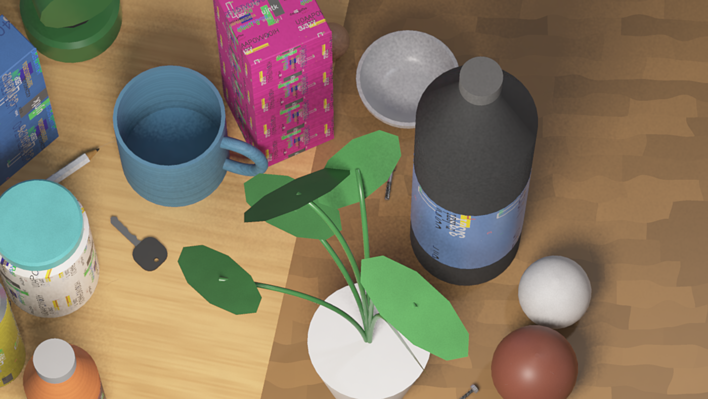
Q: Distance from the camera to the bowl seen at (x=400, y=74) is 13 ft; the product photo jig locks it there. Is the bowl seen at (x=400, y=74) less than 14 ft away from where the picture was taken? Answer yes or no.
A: yes
